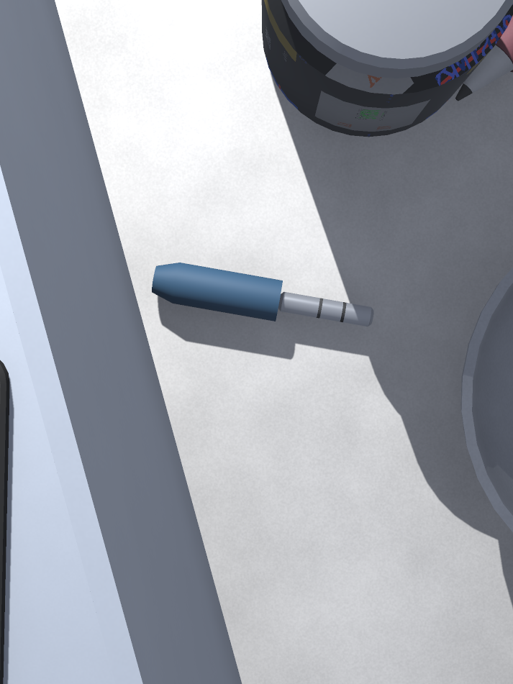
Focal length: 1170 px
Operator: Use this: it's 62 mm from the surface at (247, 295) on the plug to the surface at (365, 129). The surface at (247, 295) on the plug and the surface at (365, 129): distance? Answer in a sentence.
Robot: It comes to 62 mm.
